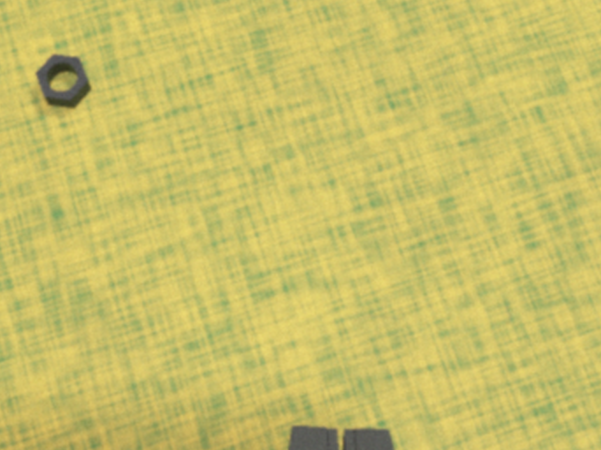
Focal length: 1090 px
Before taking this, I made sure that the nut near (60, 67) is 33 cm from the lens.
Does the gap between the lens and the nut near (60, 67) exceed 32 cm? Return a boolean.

True

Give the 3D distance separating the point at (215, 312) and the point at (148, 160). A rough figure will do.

5 cm

